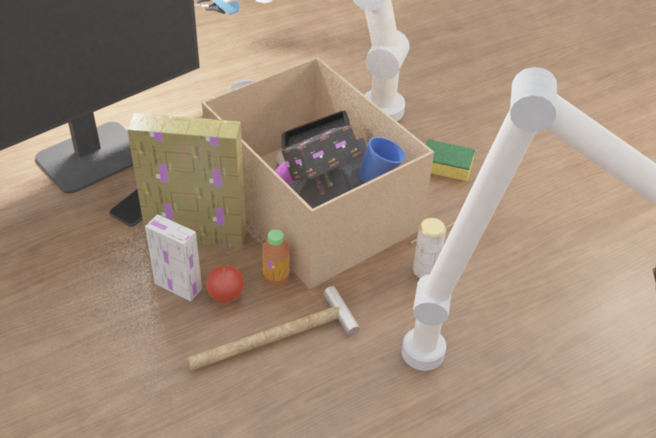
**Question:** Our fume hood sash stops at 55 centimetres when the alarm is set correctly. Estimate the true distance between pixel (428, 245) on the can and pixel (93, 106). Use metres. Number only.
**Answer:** 0.81

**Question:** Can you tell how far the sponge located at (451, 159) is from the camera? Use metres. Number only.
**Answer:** 1.97

